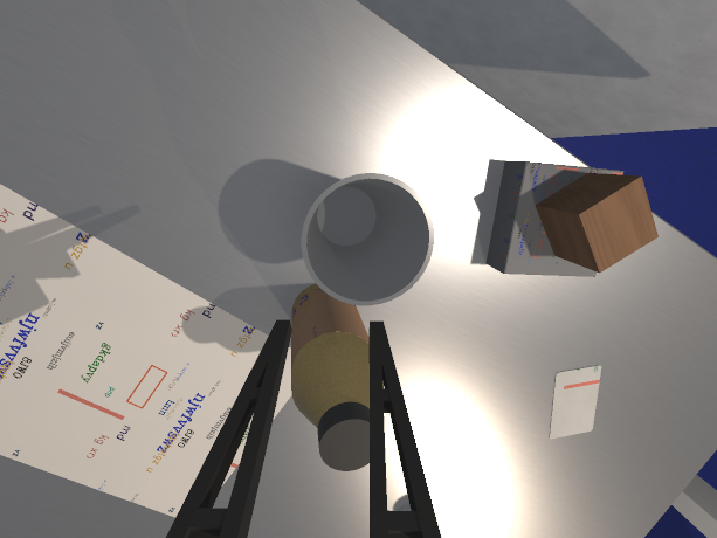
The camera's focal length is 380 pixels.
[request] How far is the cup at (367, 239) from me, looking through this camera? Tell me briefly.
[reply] The z-distance from the camera to the cup at (367, 239) is 31.1cm.
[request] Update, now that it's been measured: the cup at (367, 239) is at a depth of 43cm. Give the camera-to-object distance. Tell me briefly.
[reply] In camera coordinates, the cup at (367, 239) has a depth of 43cm.
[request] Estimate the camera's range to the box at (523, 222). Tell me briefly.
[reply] The box at (523, 222) is at a depth of 41.9cm.
